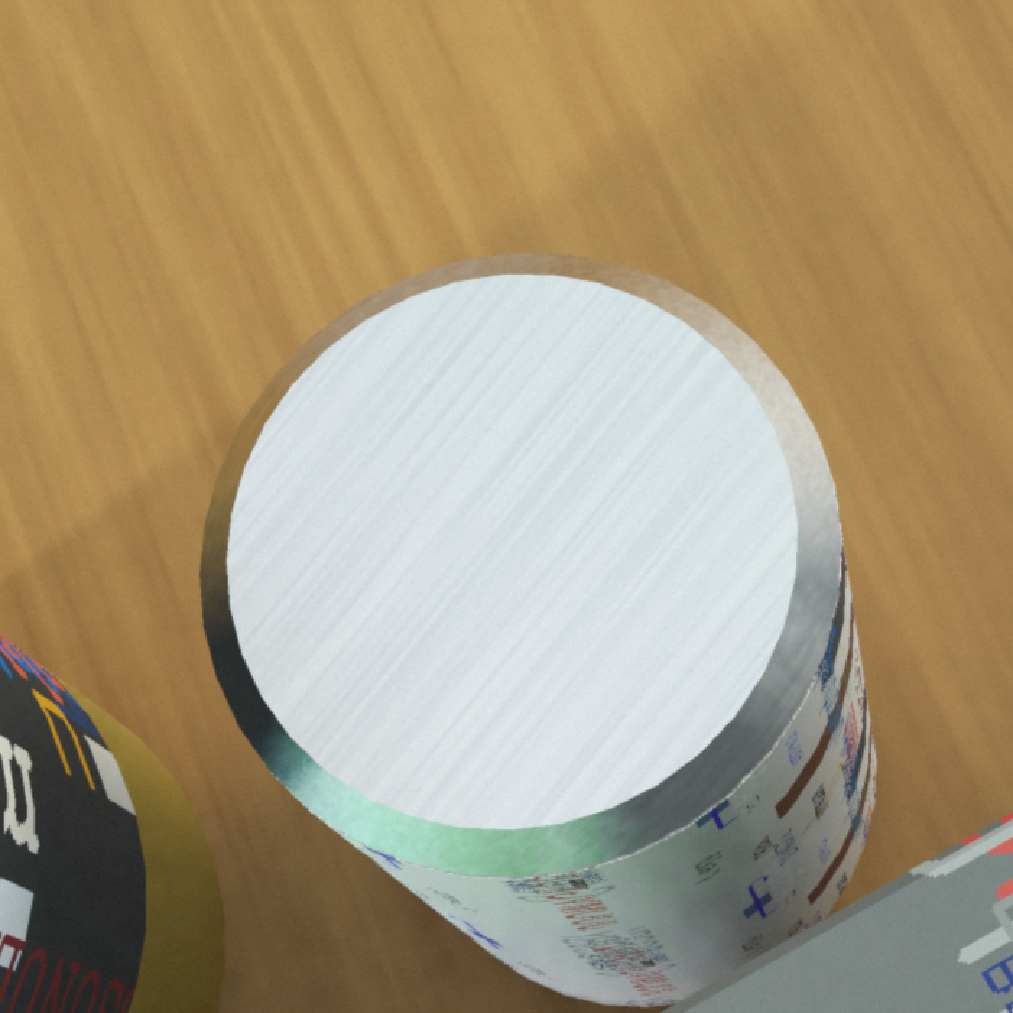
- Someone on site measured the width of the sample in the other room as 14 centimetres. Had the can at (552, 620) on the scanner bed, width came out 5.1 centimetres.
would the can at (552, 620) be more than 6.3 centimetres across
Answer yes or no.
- No.
